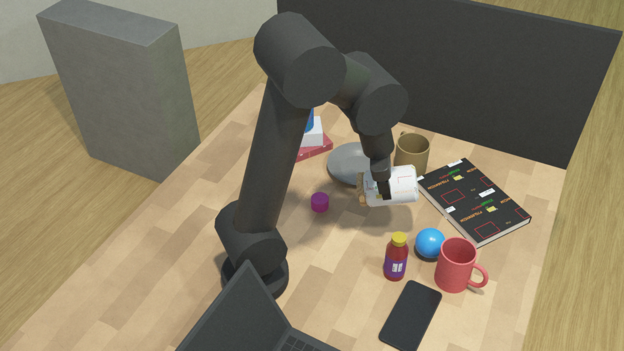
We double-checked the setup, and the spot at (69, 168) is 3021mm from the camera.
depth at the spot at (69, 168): 3021mm
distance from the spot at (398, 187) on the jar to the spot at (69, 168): 2335mm
